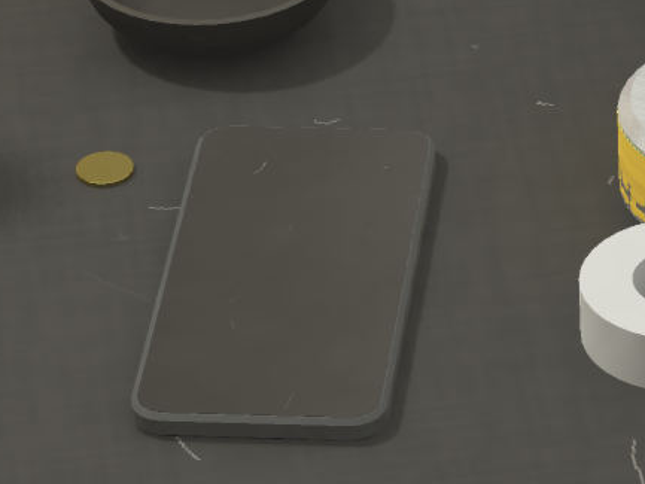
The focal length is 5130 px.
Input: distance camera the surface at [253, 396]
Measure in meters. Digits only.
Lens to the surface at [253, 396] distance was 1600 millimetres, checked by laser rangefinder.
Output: 1.6
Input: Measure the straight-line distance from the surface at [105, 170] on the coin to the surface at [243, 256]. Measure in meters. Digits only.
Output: 0.08
